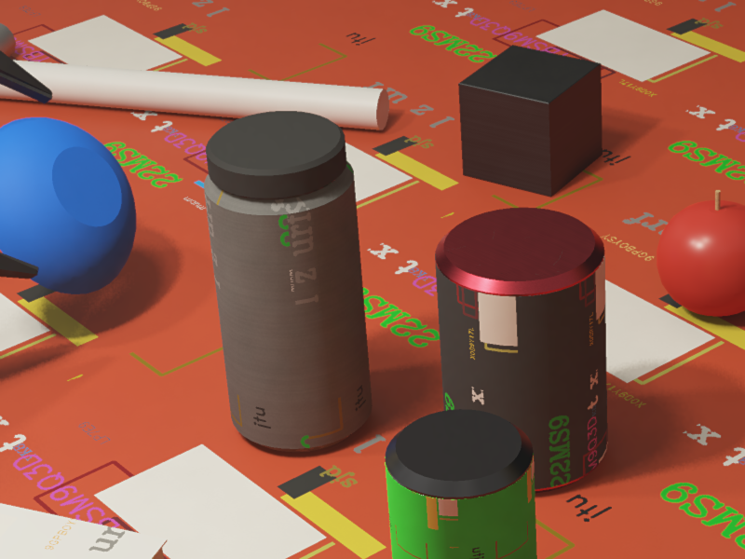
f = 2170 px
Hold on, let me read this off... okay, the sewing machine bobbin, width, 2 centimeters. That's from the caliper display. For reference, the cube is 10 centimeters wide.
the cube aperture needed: 10 centimeters.
